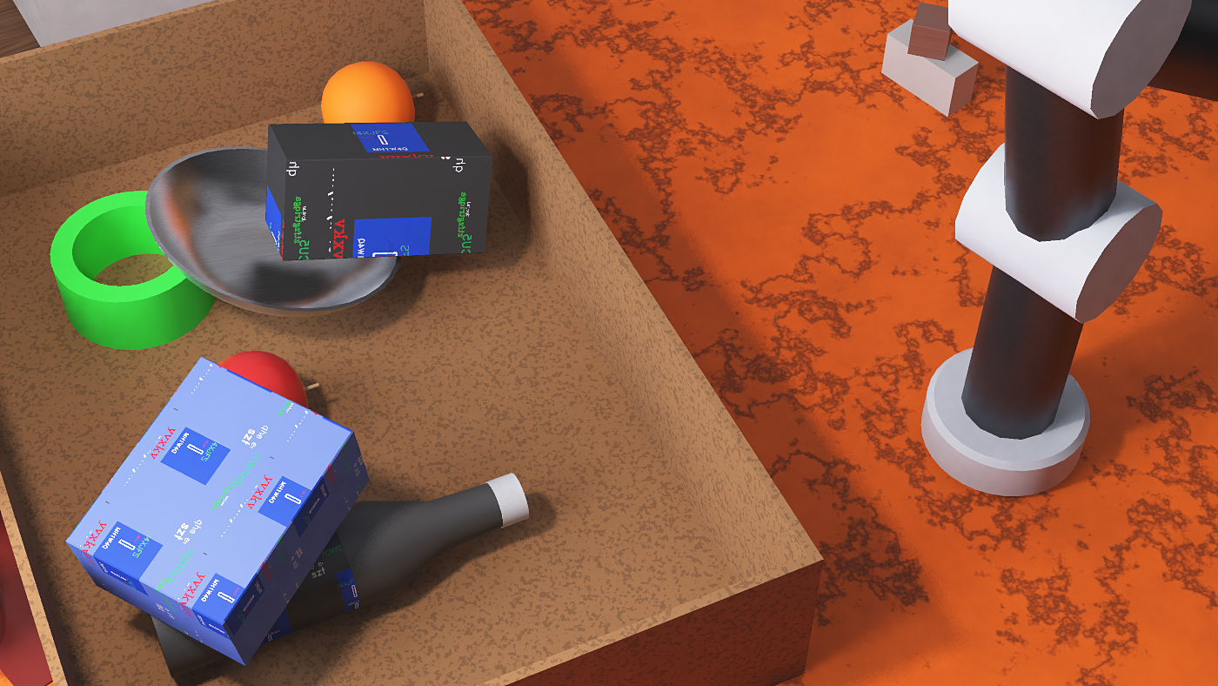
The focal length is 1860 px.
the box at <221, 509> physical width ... 12 centimeters
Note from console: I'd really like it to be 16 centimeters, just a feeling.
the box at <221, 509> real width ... 12 centimeters
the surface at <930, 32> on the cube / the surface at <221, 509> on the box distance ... 68 centimeters
